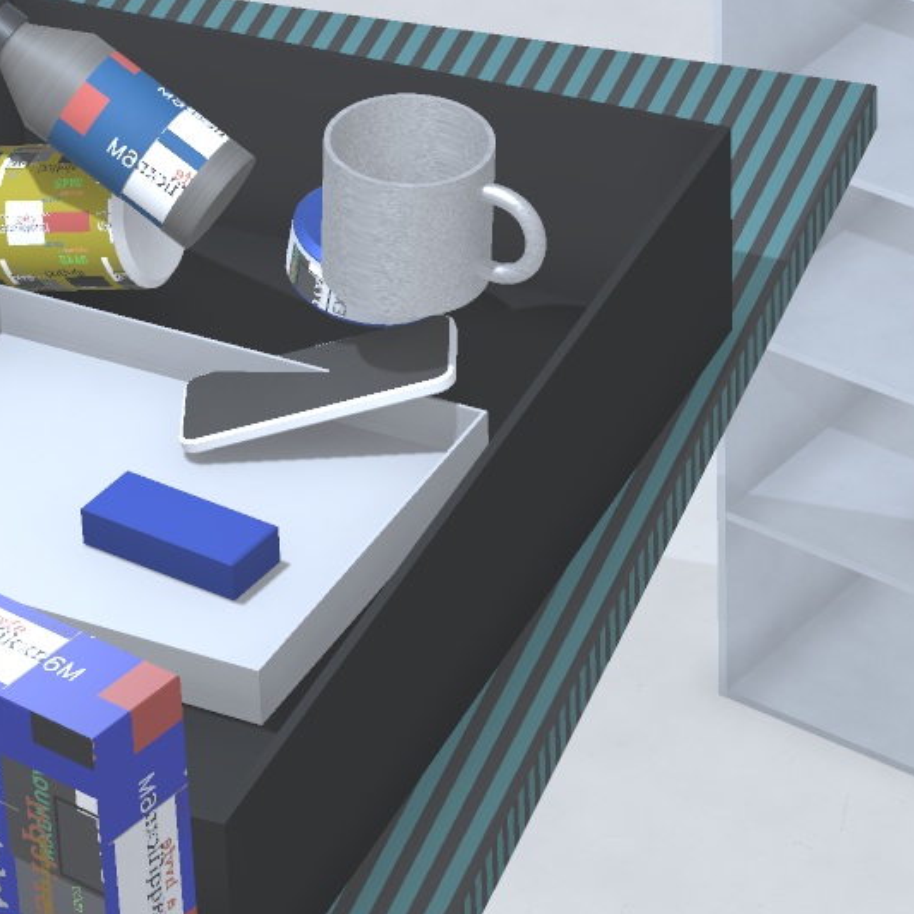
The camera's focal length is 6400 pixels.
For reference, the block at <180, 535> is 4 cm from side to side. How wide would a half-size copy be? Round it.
2 cm
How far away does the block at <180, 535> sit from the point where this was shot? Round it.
293 cm
